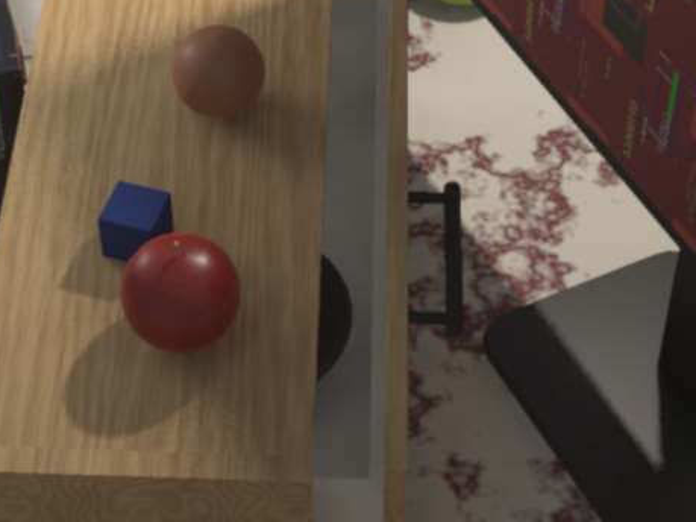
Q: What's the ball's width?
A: roughly 55mm
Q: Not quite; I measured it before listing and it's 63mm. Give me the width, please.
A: 63mm
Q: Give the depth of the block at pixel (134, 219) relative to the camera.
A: roughly 1233mm
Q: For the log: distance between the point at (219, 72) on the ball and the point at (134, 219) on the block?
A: roughly 129mm
